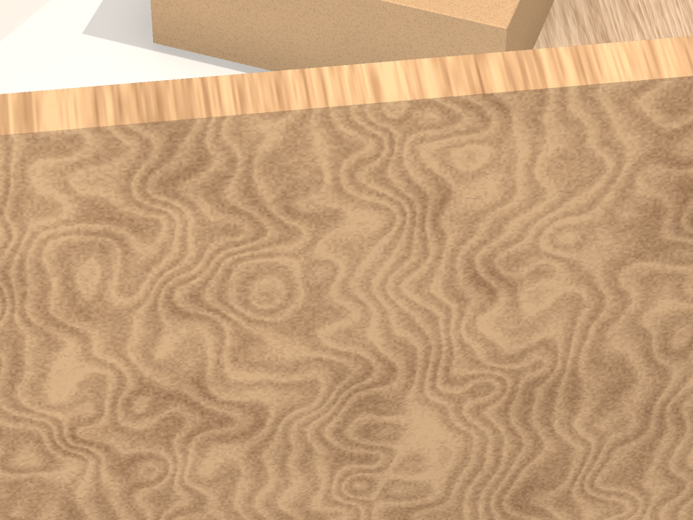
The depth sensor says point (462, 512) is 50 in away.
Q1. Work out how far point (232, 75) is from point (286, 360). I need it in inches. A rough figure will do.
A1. Approx. 6 in

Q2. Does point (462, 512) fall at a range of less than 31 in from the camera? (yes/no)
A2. No

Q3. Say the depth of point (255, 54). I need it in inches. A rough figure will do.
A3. Approx. 76 in

